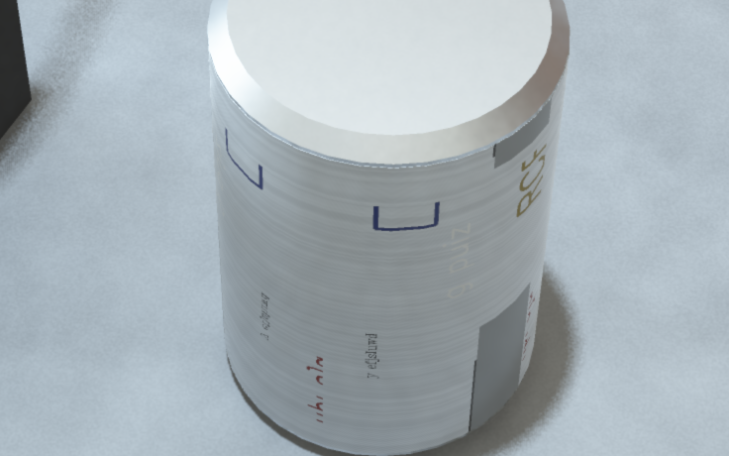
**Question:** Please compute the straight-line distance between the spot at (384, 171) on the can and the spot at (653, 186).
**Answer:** Around 152 millimeters

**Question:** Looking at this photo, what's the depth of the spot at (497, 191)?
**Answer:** Around 464 millimeters

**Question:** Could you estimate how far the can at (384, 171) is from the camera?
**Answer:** Around 447 millimeters

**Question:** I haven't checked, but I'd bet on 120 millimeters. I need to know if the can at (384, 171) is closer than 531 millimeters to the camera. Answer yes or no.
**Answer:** Yes

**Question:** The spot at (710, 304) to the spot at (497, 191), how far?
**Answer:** Around 114 millimeters

